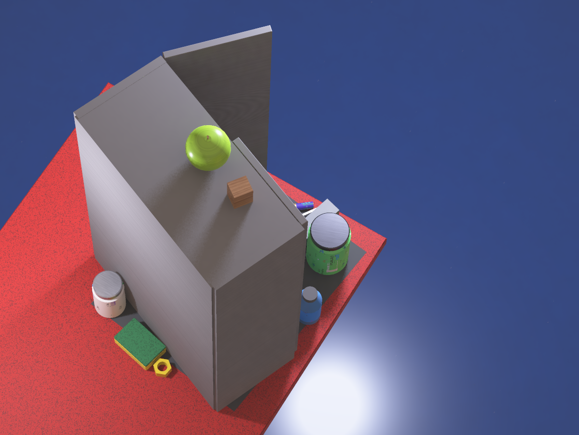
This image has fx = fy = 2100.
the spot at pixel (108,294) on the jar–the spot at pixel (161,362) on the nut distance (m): 0.2
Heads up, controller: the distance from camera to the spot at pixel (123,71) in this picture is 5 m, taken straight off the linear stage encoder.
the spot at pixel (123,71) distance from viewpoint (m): 5
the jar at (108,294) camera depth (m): 3.9
